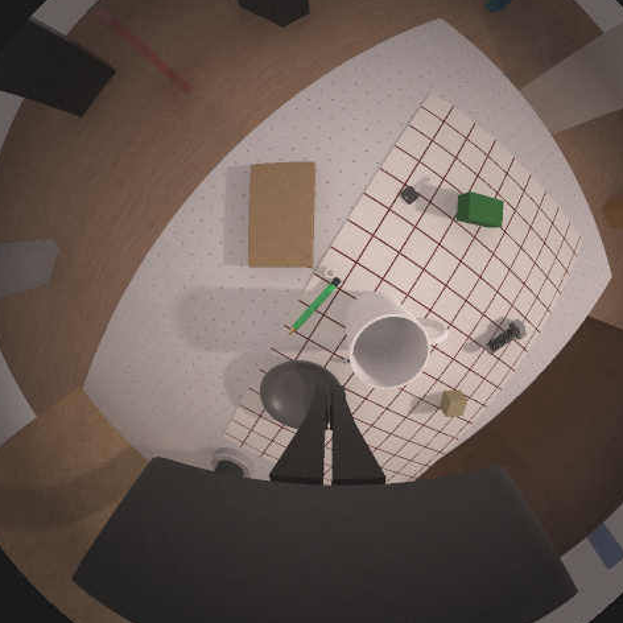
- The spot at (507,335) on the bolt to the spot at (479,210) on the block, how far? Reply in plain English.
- Measured point to point, the spot at (507,335) on the bolt and the spot at (479,210) on the block are 19.8 cm apart.
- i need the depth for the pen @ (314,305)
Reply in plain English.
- The pen @ (314,305) sits 34.2 cm from the camera.
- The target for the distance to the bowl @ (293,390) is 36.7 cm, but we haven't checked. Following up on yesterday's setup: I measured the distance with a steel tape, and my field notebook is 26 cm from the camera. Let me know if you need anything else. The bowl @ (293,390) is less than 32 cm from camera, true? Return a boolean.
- False
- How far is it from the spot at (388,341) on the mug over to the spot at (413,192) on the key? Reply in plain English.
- In the real scene, the spot at (388,341) on the mug and the spot at (413,192) on the key are separated by 21 cm, point to point.
